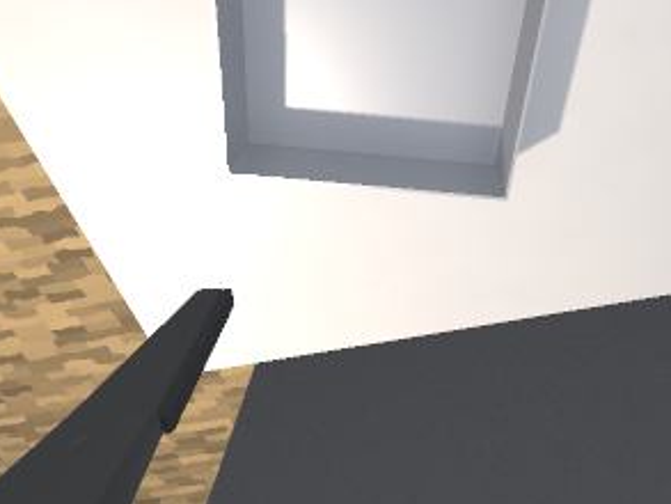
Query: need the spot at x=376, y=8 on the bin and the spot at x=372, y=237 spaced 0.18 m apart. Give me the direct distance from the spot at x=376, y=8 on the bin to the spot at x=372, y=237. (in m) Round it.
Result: About 0.22 m.
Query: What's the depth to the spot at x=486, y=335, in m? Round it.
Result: About 0.78 m.
